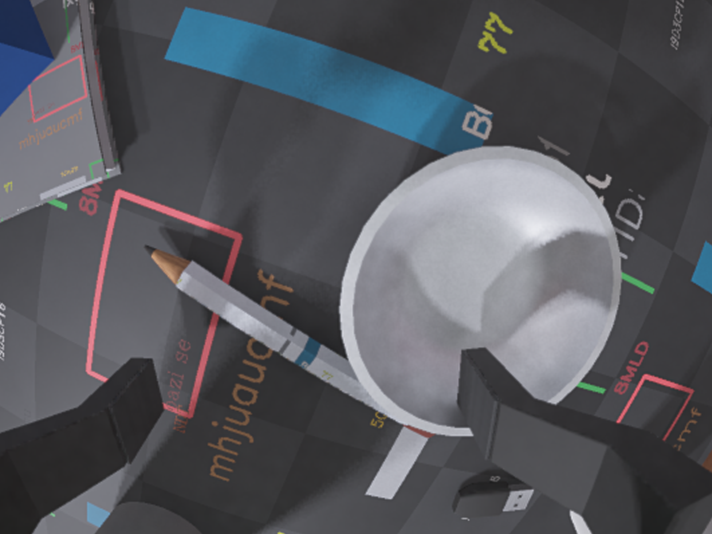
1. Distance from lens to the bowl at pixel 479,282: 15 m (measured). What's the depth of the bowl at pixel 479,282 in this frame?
Roughly 0.122 m. The 15 m figure must have the wrong number or unit.
